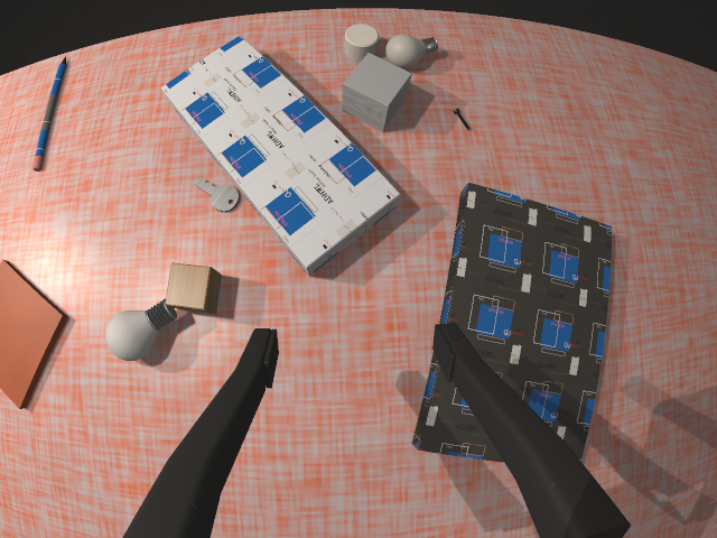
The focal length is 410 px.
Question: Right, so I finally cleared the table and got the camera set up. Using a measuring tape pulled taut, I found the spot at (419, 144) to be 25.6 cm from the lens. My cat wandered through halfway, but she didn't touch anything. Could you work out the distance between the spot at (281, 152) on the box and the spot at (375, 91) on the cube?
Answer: 6.8 cm

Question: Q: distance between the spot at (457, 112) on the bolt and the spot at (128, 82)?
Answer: 24.7 cm

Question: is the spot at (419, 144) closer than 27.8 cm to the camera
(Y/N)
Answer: Y

